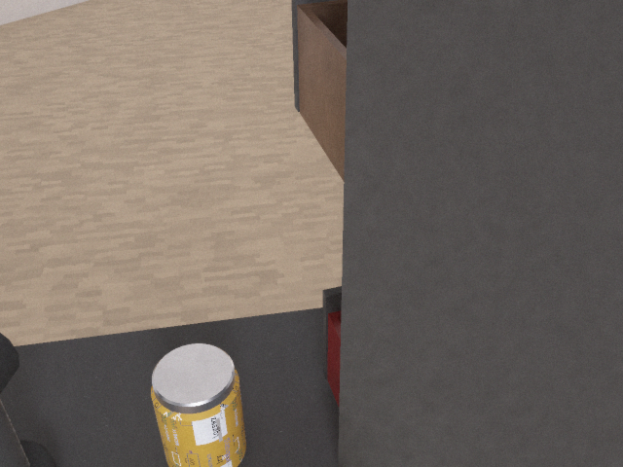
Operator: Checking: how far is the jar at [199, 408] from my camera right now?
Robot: 63.6 centimetres.
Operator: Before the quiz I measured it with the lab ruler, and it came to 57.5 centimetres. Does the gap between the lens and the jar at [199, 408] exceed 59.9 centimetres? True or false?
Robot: False.
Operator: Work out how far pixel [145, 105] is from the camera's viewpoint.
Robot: 263.7 centimetres.
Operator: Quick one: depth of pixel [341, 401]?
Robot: 57.8 centimetres.
